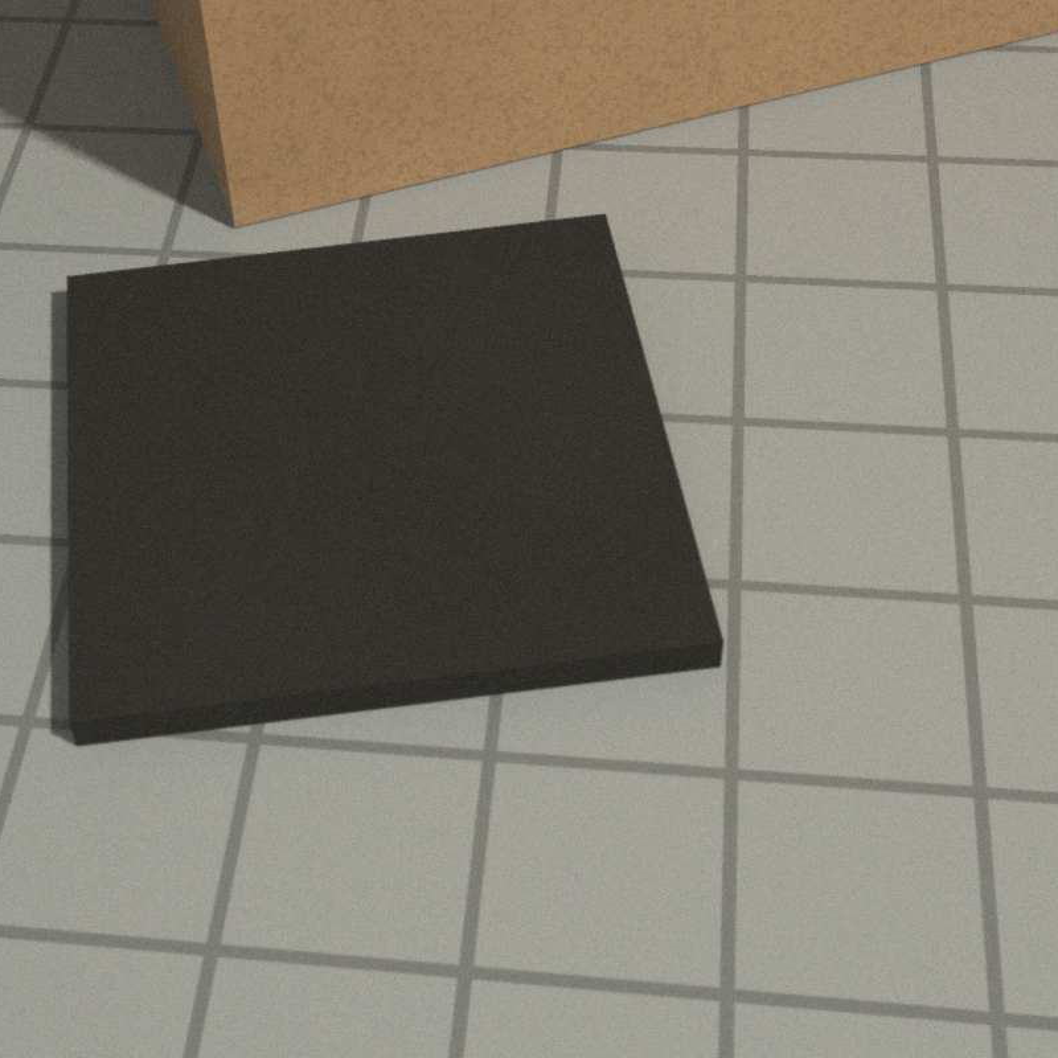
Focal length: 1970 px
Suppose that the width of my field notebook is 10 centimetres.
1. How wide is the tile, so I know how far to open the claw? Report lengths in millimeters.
Maybe 106mm.
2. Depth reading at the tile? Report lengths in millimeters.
The depth is 346mm.
